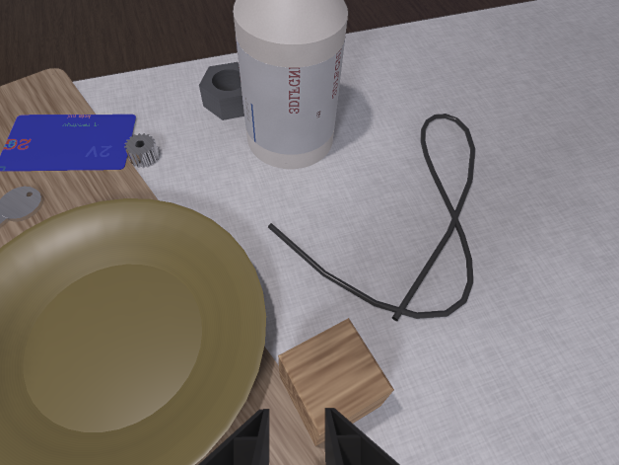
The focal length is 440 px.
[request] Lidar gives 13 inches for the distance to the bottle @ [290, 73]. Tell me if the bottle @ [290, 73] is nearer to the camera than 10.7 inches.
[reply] no
